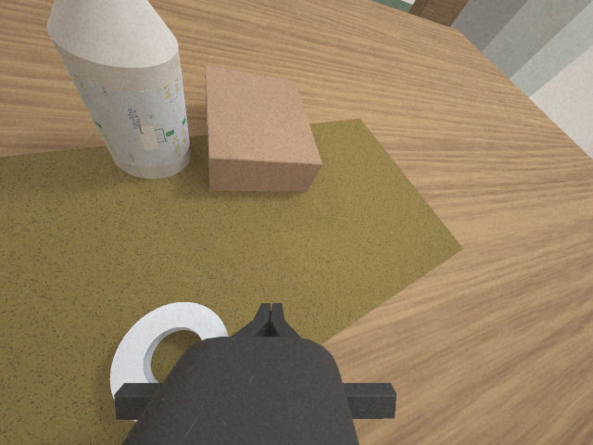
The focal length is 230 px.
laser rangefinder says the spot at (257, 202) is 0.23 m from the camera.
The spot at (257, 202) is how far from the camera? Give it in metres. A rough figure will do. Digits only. 0.23
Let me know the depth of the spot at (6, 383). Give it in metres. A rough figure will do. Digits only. 0.13
